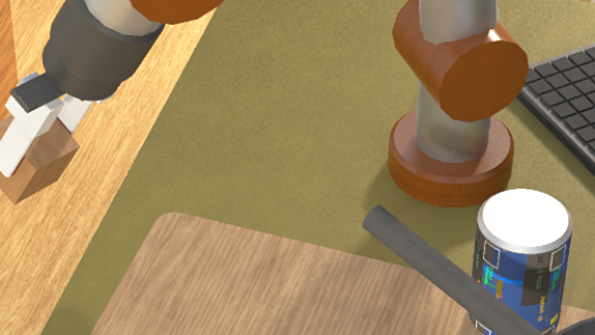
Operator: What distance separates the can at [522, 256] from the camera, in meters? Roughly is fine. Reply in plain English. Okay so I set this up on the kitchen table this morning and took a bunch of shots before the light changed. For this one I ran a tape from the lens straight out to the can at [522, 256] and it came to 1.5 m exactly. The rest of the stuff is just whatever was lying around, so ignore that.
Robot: Relative to the camera, the can at [522, 256] sits at a depth of 1.5 m.
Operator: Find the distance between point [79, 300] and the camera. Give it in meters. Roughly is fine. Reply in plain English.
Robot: Seen from the camera, point [79, 300] lies at a depth of 1.6 m.
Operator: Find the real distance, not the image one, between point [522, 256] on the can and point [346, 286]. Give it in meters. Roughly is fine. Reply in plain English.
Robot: The straight-line distance between point [522, 256] on the can and point [346, 286] is 0.2 m.
